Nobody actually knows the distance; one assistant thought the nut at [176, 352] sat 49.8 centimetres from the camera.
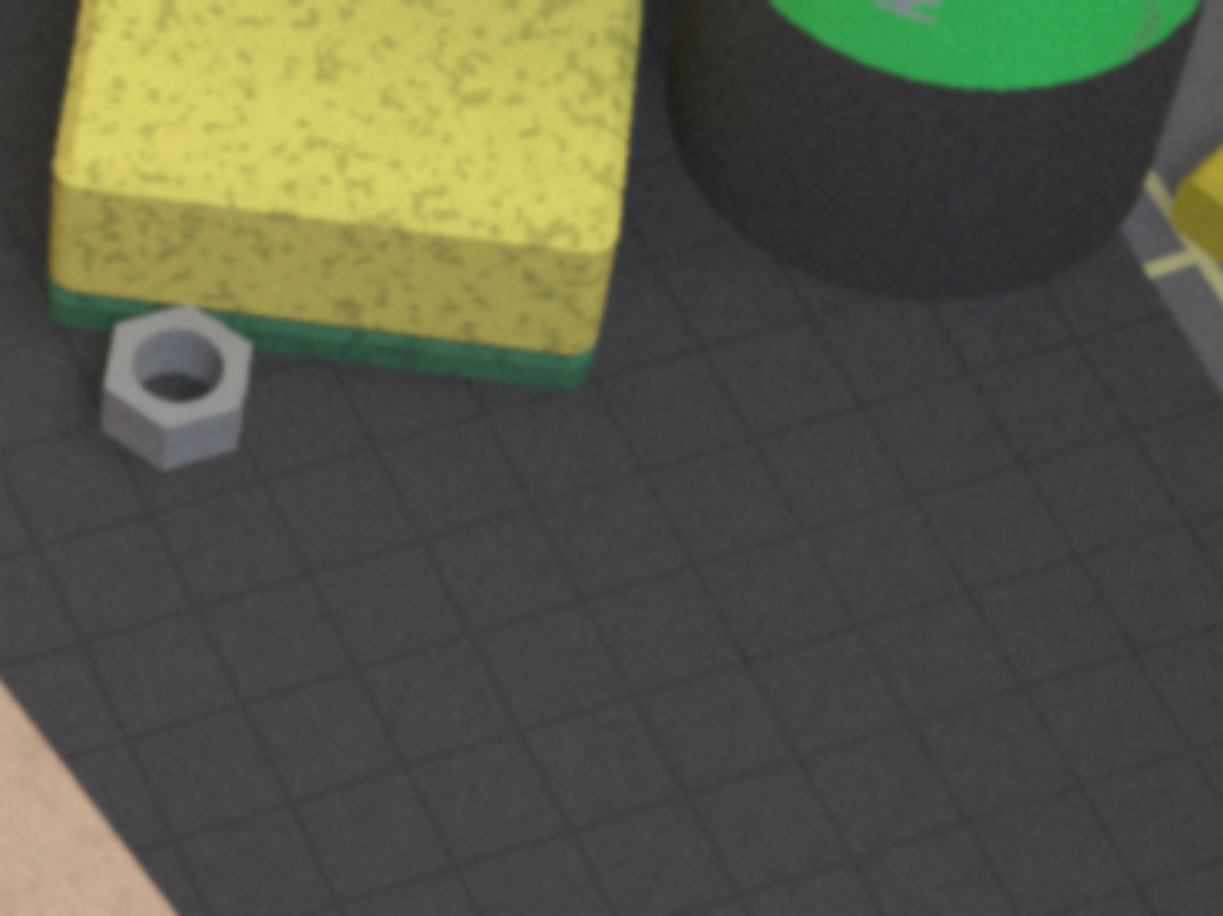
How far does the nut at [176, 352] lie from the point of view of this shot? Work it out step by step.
True size ~ 1.6 cm
Edge pixels: (107, 375), (244, 398)
Size in pixels = sqrt((244 - 107)**2 + (398 - 375)**2) = 139 px
Focal length ~ 5440 px
Depth = focal length * true size / size in pixels = 5440 * 1.6 / 139 = 62.6 cm
